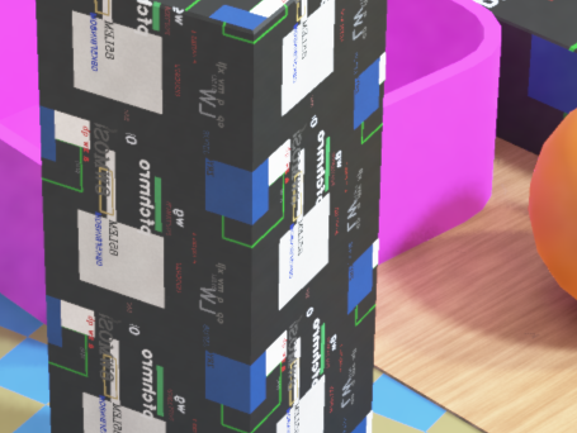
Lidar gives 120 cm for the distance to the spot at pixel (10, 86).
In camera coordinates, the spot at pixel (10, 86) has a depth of 120 cm.
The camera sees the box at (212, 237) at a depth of 86.9 cm.
